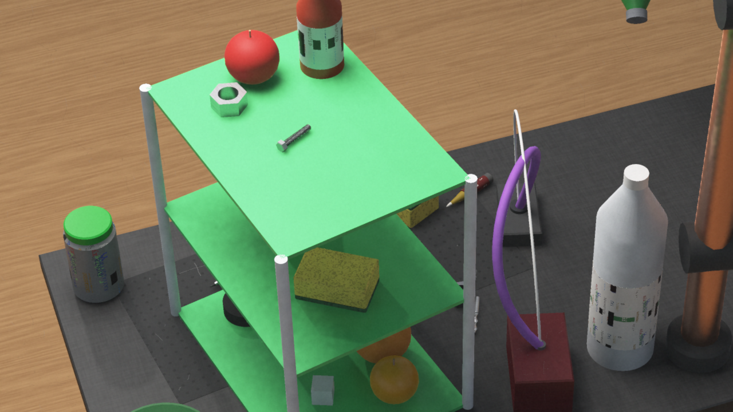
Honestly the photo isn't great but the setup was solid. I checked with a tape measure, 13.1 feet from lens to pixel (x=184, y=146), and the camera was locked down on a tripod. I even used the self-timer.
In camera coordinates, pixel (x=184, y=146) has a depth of 13.1 feet.
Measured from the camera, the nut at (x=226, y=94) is 7.6 feet away.
